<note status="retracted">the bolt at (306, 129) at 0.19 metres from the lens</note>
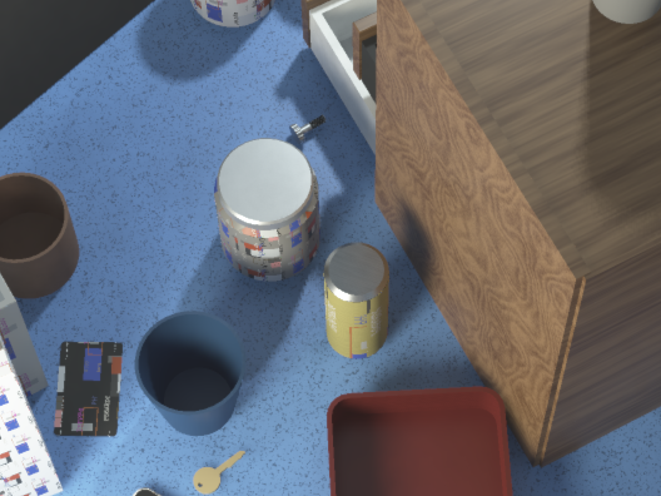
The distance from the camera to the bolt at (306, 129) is 1.9 metres.
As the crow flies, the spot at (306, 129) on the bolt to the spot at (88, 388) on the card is 0.31 metres.
